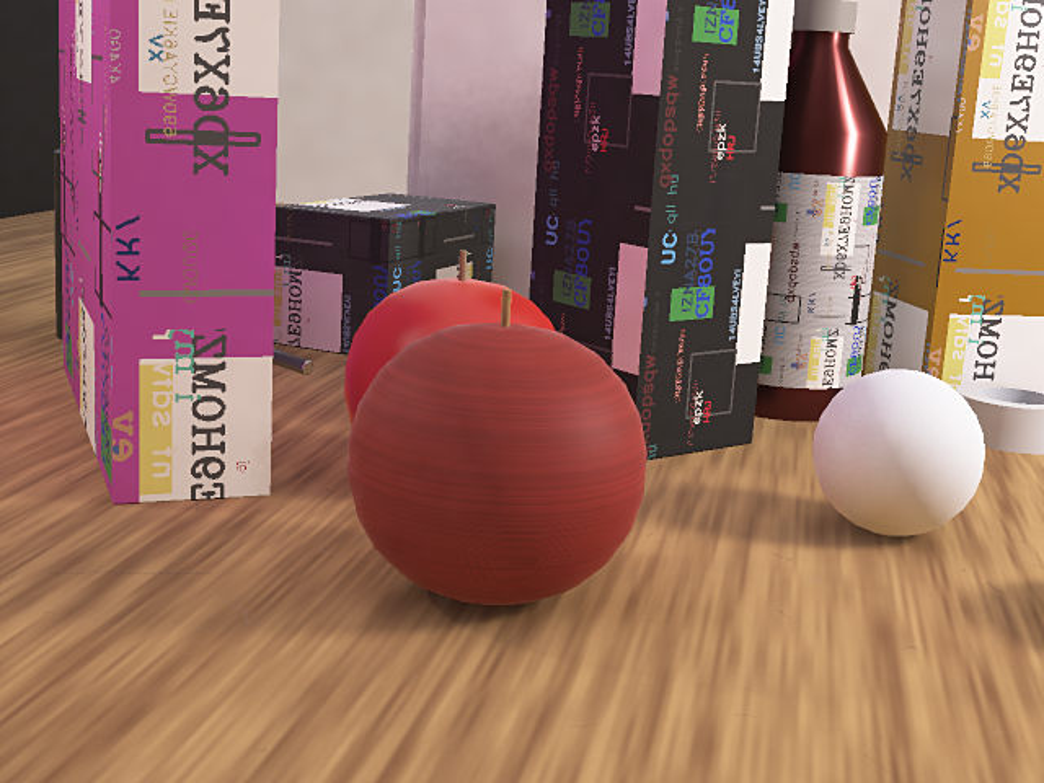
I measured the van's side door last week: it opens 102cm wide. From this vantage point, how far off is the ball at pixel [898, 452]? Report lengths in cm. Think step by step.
Real size ≈ 5.4 cm
Edge pixels: (838, 392), (958, 512)
Size in pixels = √((958 − 838)² + (512 − 392)²) = 170 px
Focal length ≈ 1430 px
Distance from the camera = focal length × real size / size in pixels = 1430 × 5.4 / 170 = 45.4 cm
